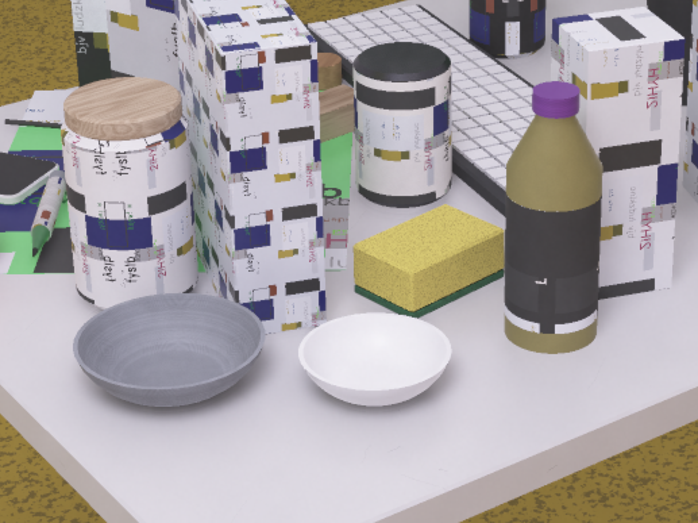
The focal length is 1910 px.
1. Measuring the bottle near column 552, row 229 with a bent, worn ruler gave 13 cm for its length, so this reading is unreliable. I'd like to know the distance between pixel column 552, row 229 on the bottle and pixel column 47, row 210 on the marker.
42 cm
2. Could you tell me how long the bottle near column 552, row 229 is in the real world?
18 cm
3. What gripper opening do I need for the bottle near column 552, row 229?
6 cm
